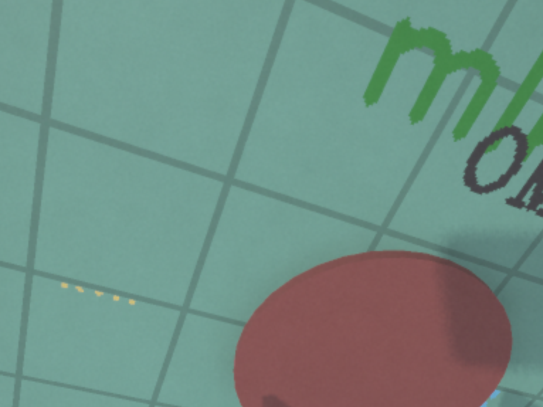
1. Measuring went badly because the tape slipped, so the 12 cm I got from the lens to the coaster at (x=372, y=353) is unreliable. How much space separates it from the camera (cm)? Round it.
Roughly 14 cm.
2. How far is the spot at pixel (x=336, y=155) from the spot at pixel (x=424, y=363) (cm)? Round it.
Roughly 8 cm.
